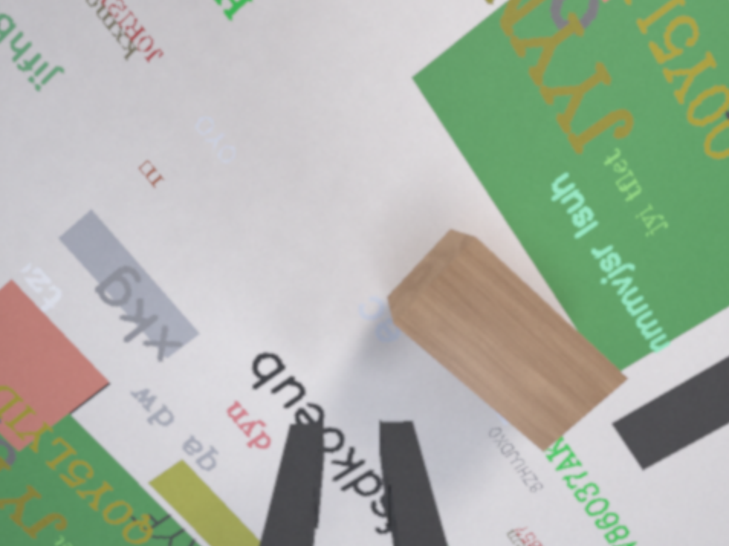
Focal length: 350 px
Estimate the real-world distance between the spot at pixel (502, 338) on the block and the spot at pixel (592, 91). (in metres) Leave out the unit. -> 0.08
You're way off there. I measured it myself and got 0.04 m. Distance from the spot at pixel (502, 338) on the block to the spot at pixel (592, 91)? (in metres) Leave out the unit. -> 0.04
